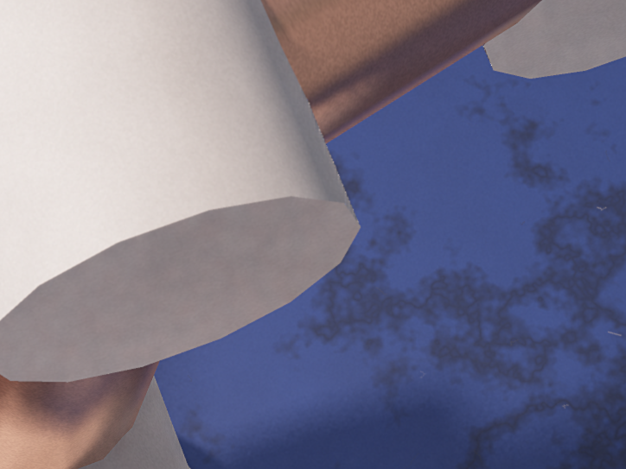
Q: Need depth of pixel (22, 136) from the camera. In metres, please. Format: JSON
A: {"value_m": 0.411}
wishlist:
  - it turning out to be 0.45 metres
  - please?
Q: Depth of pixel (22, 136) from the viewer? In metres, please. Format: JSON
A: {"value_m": 0.411}
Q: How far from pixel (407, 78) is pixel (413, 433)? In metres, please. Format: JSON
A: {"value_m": 0.327}
